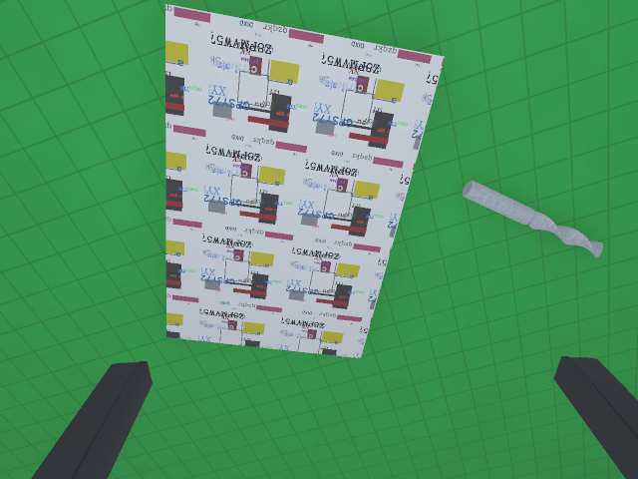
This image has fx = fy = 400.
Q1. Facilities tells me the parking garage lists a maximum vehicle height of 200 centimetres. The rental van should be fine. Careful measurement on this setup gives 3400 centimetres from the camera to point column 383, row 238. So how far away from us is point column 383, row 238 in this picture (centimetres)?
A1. I think there's been a mix-up: it looks like 27 centimetres, not 3400 centimetres.

